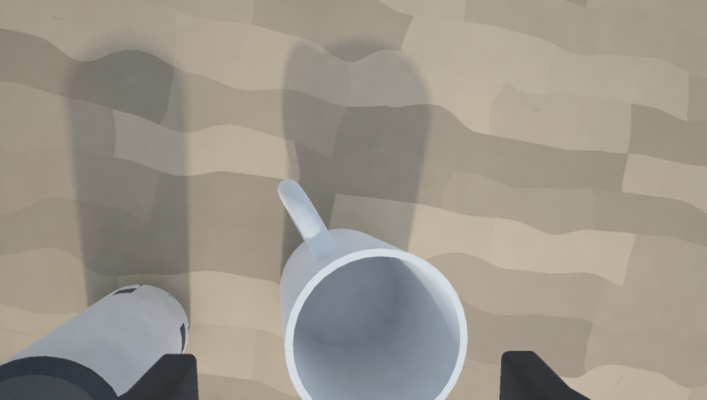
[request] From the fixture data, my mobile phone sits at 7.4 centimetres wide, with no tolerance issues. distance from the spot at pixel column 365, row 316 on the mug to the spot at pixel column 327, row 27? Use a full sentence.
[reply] The segment joining the spot at pixel column 365, row 316 on the mug and the spot at pixel column 327, row 27 has a length of 17.2 centimetres.
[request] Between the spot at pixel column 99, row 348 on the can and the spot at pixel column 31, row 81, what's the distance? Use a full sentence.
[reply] Taking depth into account, the spot at pixel column 99, row 348 on the can and the spot at pixel column 31, row 81 are 17.4 centimetres apart.
